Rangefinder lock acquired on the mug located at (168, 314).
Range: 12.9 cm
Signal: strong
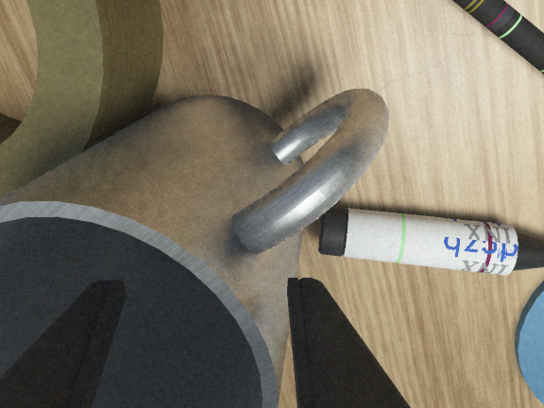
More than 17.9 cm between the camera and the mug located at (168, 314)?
nope
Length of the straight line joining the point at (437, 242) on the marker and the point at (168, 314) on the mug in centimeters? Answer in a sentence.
As the crow flies, the point at (437, 242) on the marker to the point at (168, 314) on the mug is 7.8 cm.
